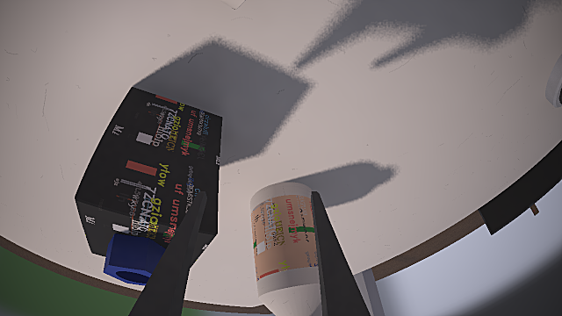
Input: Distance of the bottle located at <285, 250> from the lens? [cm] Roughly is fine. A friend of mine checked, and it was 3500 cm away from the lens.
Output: About 18 cm, going by the photo. Is 3500 cm a typo?
